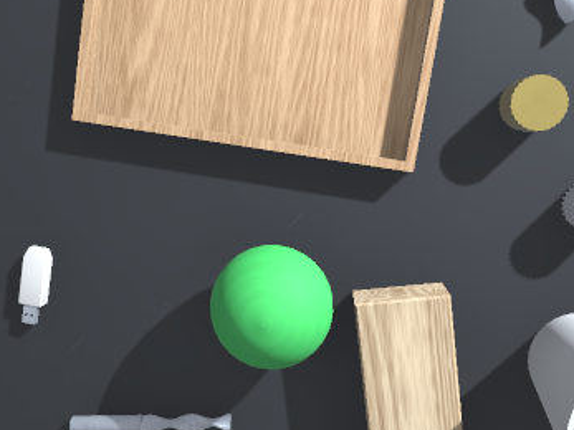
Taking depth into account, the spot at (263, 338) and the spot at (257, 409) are 3.7 inches apart.
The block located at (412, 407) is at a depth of 14.1 inches.
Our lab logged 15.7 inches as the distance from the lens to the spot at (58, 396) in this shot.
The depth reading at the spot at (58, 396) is 15.7 inches.
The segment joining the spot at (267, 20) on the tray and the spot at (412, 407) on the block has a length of 8.8 inches.
